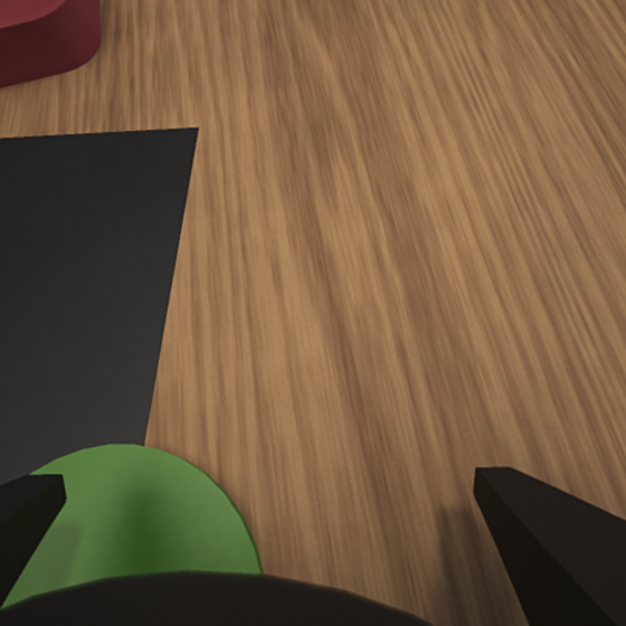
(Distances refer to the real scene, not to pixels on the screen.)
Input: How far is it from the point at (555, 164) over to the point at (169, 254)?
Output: 142 millimeters
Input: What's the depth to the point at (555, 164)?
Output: 162 millimeters
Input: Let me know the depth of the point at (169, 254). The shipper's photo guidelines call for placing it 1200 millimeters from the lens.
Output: 162 millimeters
